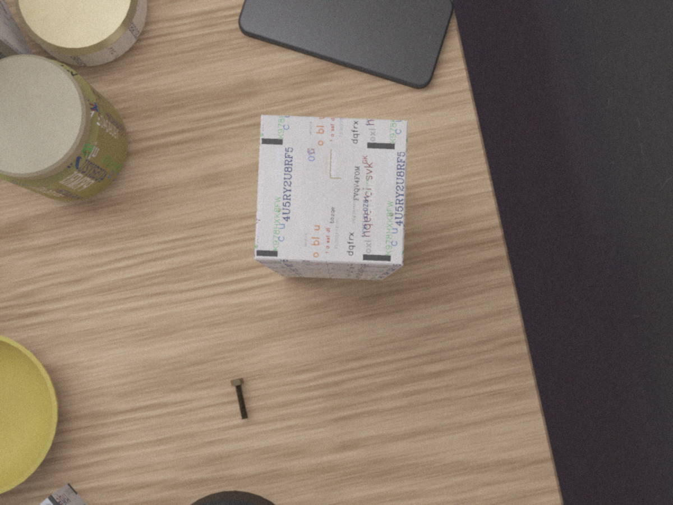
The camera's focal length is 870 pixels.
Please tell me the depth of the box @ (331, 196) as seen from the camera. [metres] Approx. 0.411 m
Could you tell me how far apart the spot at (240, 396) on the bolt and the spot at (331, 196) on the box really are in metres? Approx. 0.238 m
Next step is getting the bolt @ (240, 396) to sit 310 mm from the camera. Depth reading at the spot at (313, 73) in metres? Approx. 0.624 m
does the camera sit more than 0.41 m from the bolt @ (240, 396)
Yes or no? Yes
